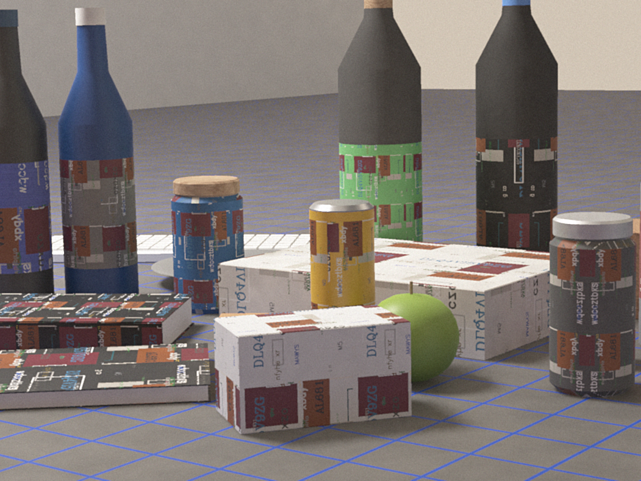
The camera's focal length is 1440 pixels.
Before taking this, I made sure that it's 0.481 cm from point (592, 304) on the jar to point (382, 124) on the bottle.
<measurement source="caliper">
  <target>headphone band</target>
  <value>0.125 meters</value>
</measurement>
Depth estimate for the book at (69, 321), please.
roughly 1.248 meters

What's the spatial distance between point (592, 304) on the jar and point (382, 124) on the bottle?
Roughly 0.481 meters. The 0.481 cm figure must have the wrong number or unit.

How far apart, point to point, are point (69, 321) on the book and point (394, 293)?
roughly 0.283 meters

